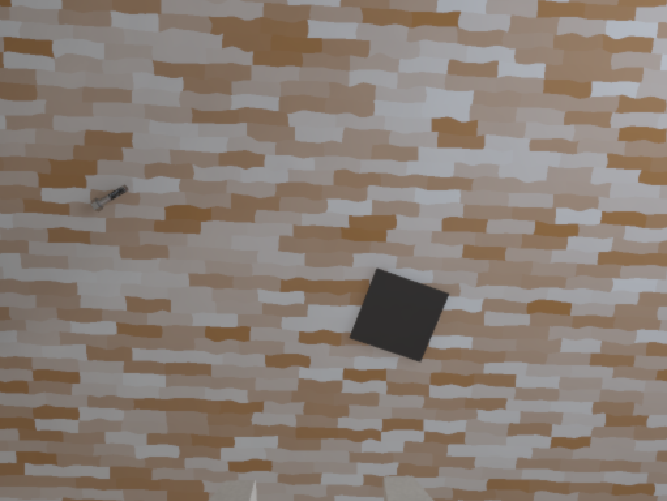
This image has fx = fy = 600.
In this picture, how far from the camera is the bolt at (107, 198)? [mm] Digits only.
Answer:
399
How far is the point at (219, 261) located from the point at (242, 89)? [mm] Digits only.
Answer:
117
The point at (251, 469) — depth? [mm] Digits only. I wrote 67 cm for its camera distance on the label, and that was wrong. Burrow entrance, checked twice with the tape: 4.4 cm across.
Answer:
455
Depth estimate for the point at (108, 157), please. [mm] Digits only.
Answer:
398
